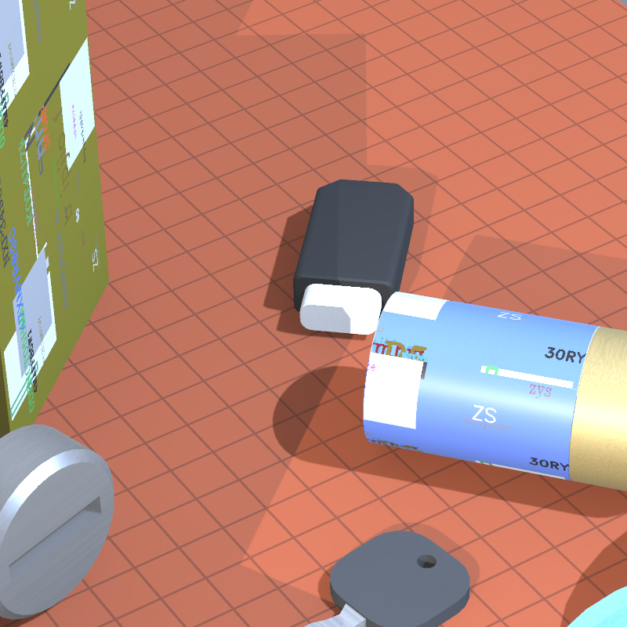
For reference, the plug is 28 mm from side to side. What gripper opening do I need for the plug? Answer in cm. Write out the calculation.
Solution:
Physical size = 2.8 cm, as given
So the width is 2.8 cm.
